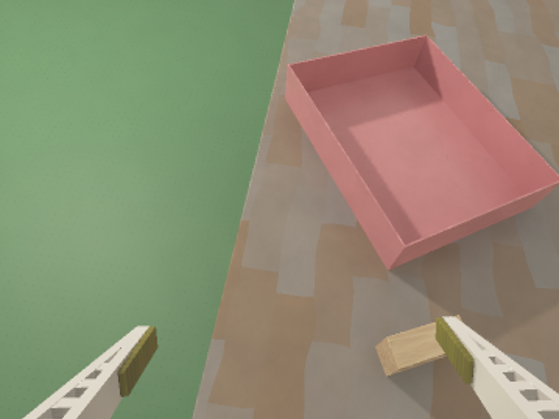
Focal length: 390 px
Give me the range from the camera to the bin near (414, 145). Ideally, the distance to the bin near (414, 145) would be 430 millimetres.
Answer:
538 millimetres.
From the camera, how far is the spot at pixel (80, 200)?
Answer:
1240 millimetres.
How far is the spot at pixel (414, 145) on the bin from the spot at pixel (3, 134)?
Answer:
1385 millimetres.
